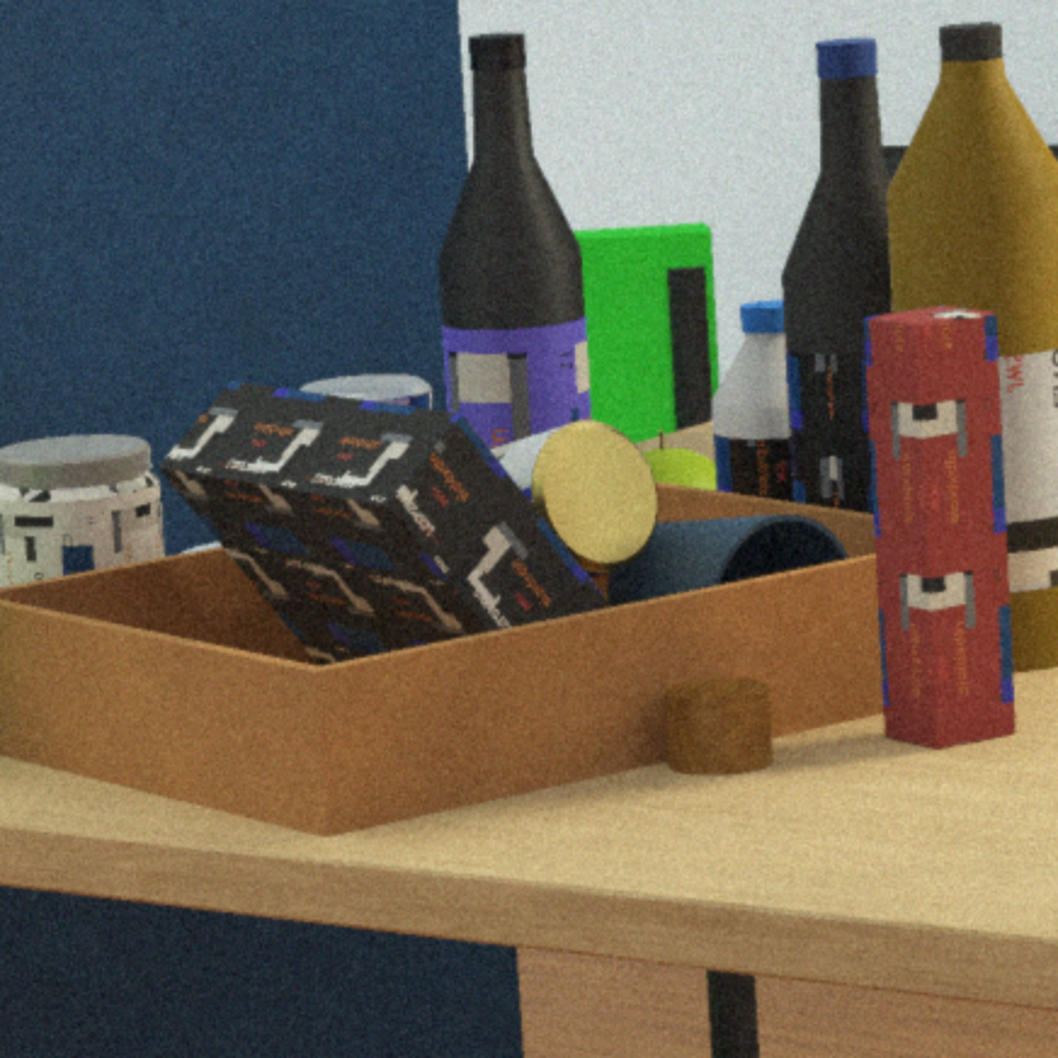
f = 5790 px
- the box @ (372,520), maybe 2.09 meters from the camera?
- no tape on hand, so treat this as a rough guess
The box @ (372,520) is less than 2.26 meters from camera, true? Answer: no
